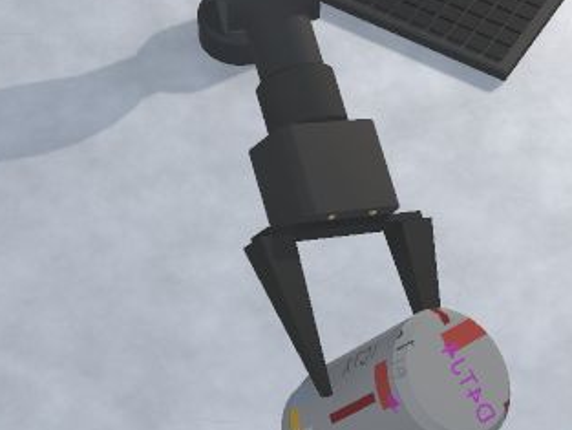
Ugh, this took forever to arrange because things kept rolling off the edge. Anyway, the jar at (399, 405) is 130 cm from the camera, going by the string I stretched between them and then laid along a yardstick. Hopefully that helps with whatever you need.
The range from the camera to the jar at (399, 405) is 130 cm.
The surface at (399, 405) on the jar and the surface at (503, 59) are 67 cm apart.
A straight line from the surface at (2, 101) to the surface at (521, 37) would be 53 cm long.
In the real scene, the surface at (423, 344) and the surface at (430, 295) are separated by 13 cm, point to point.
